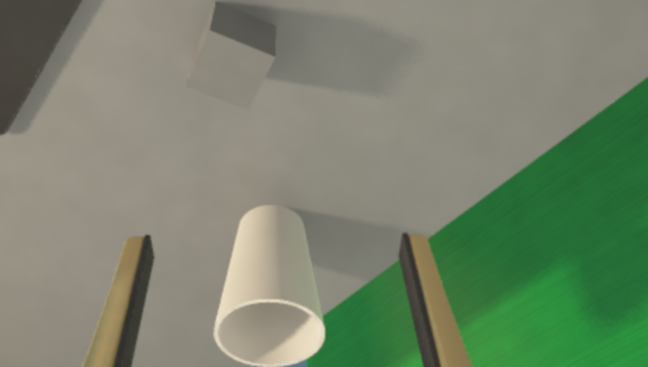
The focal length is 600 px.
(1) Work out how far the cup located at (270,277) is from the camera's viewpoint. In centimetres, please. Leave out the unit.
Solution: 43.8
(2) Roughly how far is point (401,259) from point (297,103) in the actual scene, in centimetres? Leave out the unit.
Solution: 30.7
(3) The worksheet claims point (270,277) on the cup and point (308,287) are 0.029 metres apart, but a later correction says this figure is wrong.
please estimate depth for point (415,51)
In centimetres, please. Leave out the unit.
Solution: 42.2
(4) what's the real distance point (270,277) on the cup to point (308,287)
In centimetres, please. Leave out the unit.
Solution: 3.1
